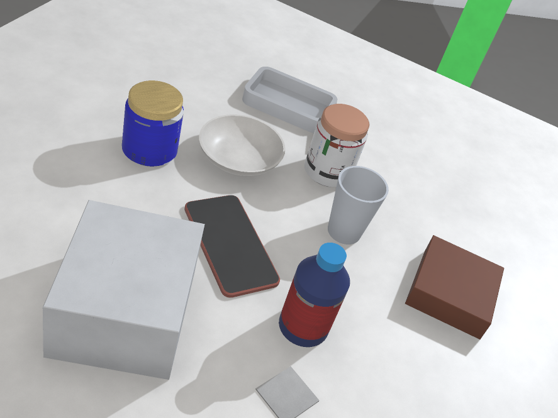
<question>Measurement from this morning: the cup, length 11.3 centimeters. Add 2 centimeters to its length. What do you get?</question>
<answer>13.3 centimeters</answer>
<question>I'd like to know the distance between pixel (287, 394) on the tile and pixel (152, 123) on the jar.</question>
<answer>41.3 centimeters</answer>
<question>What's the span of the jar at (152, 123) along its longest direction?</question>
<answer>12.3 centimeters</answer>
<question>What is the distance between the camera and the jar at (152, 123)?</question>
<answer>97.3 centimeters</answer>
